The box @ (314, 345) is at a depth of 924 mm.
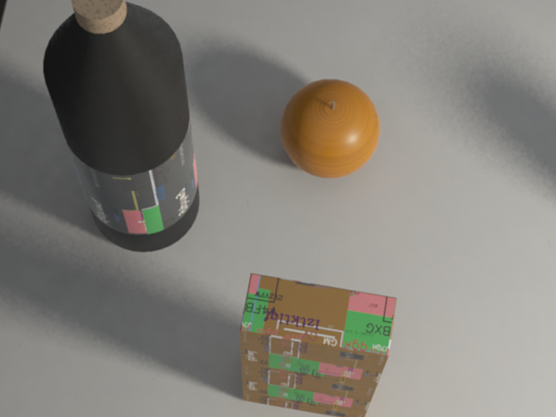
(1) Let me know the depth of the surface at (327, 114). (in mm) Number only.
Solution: 1158
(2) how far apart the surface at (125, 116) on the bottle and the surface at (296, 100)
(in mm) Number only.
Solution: 288
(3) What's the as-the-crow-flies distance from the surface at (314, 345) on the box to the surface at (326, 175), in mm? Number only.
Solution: 297
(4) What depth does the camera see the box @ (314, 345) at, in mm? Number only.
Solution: 924
